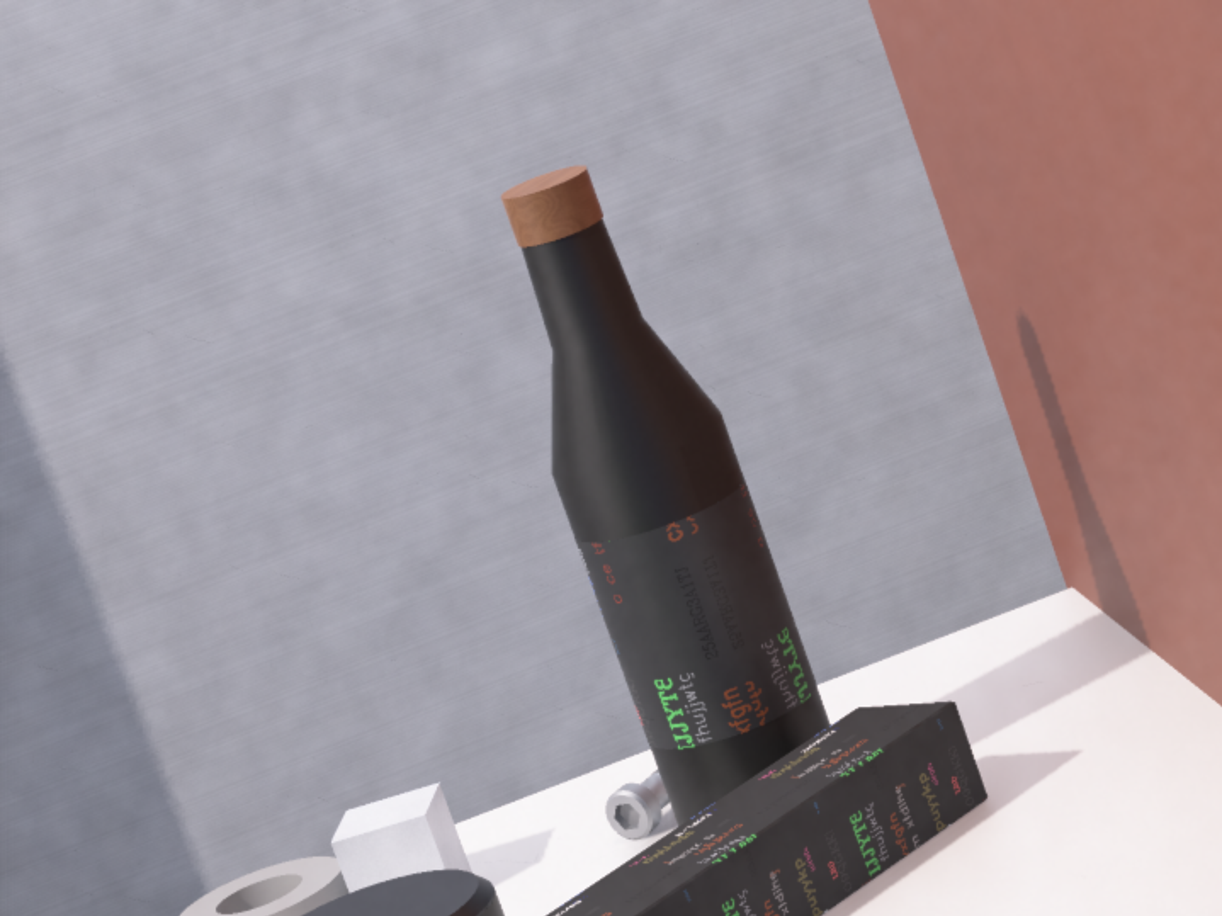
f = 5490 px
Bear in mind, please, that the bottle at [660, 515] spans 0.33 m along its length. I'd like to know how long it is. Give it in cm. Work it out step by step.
True span = 33.0 cm (given)
No estimate is needed, so the answer is 33.0 cm.
